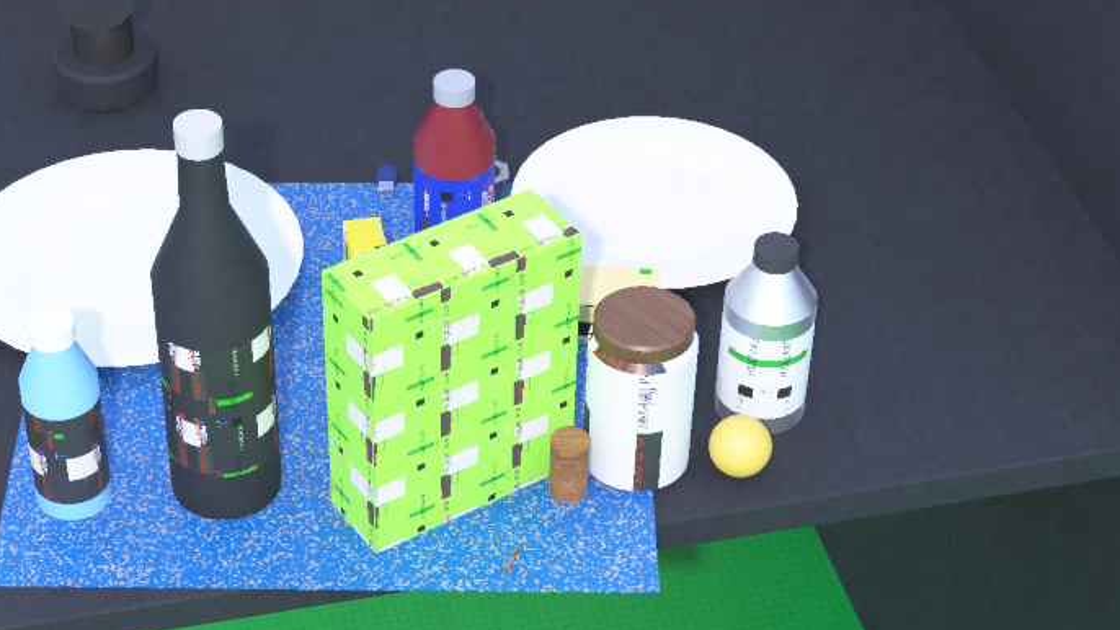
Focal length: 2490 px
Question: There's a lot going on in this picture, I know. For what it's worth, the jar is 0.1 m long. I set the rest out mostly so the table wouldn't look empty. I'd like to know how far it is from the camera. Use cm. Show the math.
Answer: True size ≈ 10.0 cm (your figure)
Edges: (633, 490), (646, 287)
Size in the image = √((646 - 633)² + (490 - 287)²) = 203 px
Distance = focal length × true size / size in the image = 2490 × 10.0 / 203 = 122.7 cm
